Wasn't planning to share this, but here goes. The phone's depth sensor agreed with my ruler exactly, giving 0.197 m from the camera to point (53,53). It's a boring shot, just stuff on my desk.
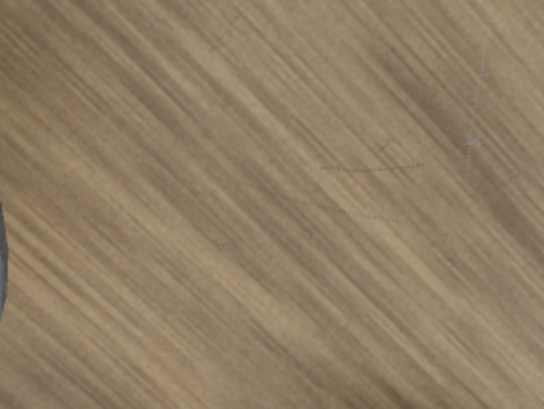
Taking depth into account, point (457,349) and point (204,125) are 0.078 m apart.
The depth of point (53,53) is 0.197 m.
